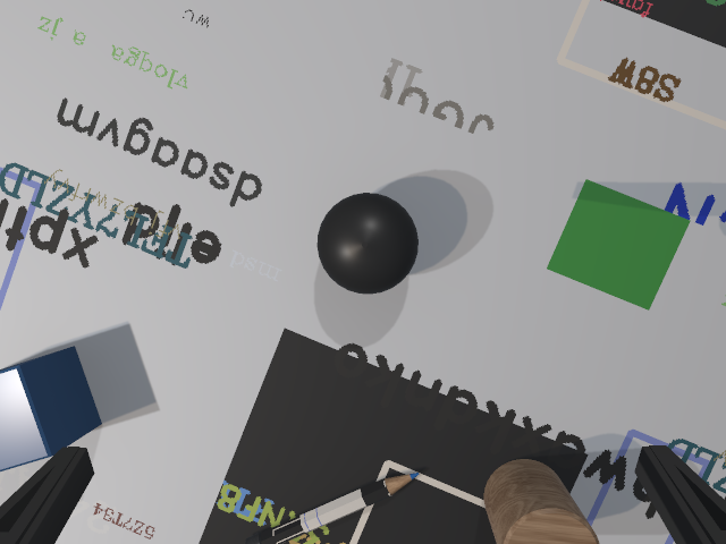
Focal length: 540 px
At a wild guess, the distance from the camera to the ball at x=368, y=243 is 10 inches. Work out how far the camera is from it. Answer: ~9 inches
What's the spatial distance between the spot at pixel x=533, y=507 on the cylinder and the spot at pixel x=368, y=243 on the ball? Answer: ~5 inches
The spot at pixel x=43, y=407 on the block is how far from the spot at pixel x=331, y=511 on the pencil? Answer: ~6 inches
